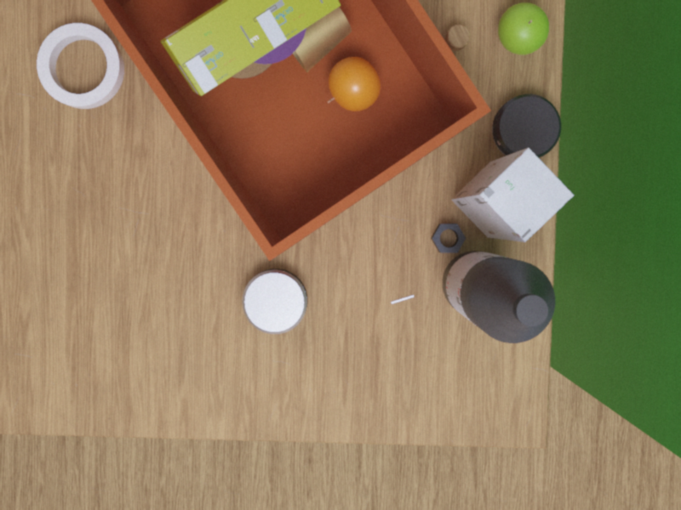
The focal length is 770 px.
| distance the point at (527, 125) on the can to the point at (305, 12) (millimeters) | 332 |
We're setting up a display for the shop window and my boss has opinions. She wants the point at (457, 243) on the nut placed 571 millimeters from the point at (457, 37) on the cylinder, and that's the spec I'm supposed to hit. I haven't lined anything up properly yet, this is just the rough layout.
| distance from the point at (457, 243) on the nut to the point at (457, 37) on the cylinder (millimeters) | 268 |
